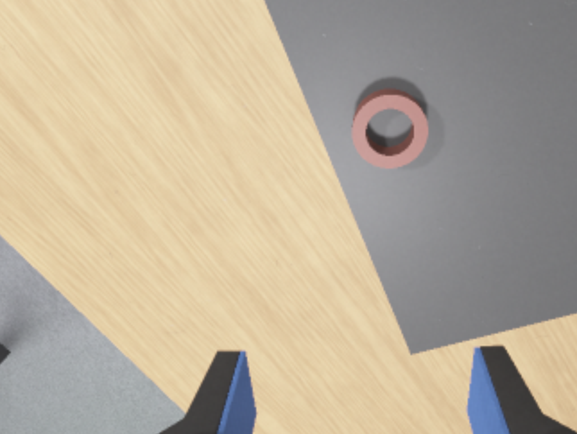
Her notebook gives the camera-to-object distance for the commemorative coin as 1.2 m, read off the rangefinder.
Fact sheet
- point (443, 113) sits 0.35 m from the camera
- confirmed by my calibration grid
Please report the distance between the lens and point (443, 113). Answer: 0.35 m
